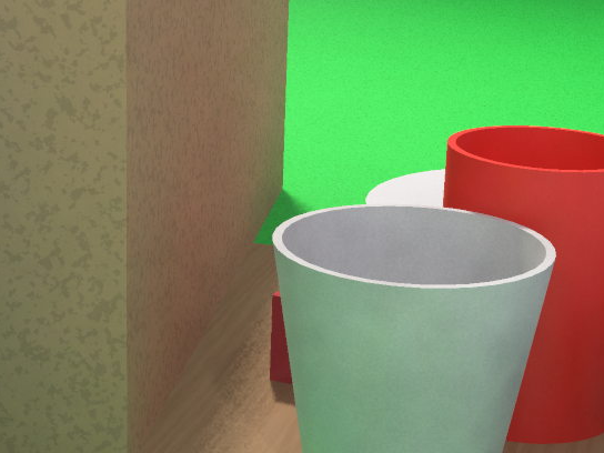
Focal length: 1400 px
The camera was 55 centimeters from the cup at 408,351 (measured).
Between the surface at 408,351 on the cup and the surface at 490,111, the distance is 90 centimeters.
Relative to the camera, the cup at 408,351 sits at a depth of 55 centimeters.
